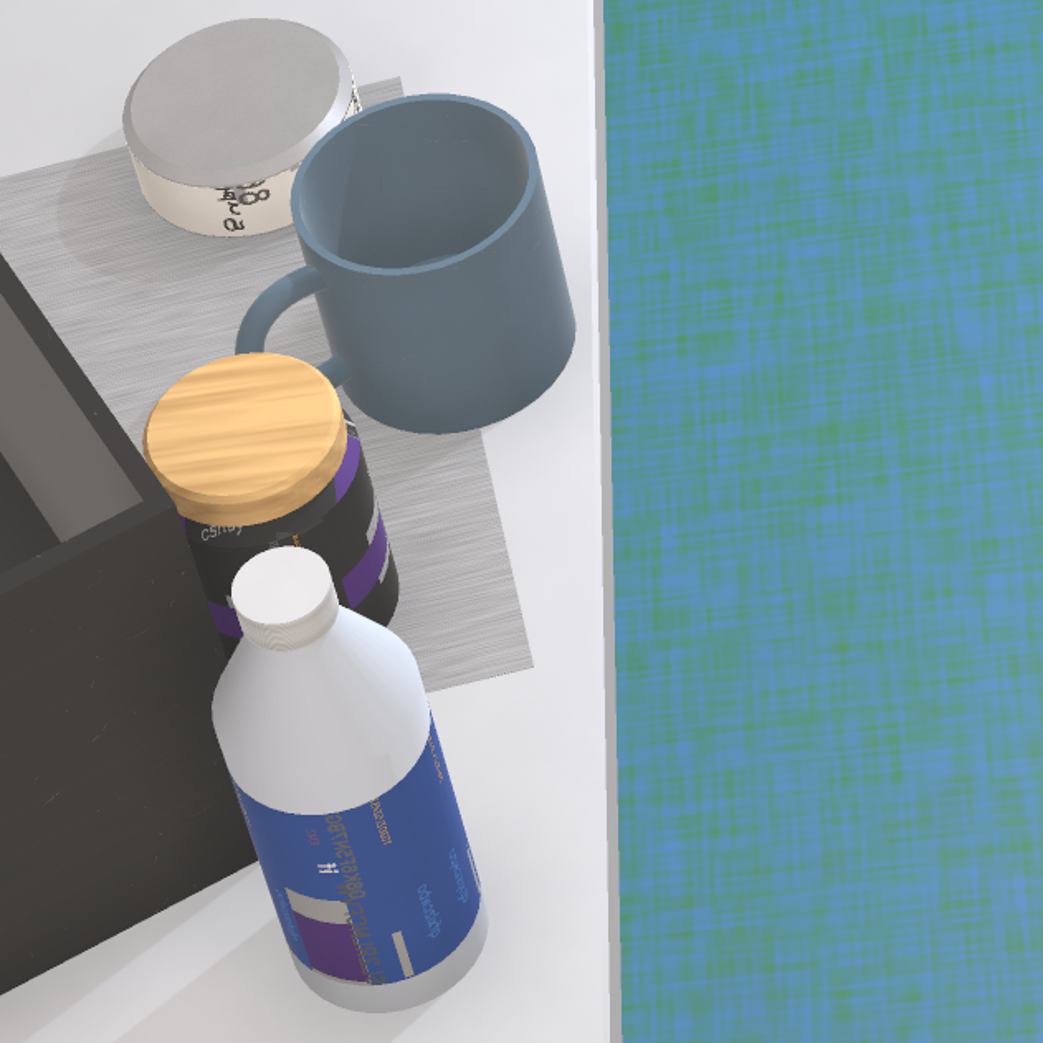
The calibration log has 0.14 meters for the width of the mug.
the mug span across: 0.14 meters.
